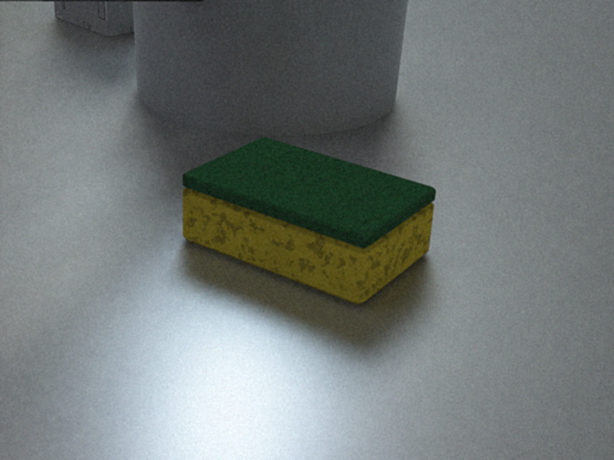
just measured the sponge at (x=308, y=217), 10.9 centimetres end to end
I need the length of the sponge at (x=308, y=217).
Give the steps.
Physical span ≈ 10.9 cm (given)
Answer: 10.9 cm
